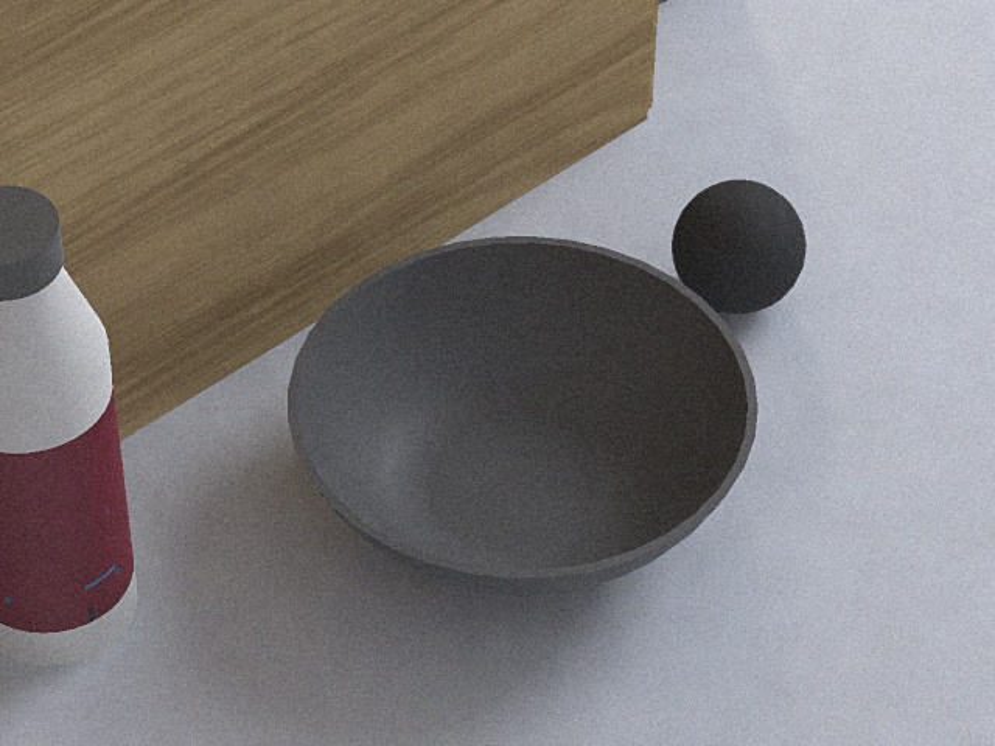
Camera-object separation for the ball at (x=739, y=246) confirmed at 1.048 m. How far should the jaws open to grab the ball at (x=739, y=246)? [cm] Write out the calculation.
Depth: about 104.8 cm (given)
Edges: (689, 203), (791, 288)
Apparent size = sqrt((791 - 689)^2 + (288 - 203)^2) = 133 px
Focal length: about 3090 px
Actual size = depth * apparent size / focal length = 104.8 * 133 / 3090 = 4.5 cm
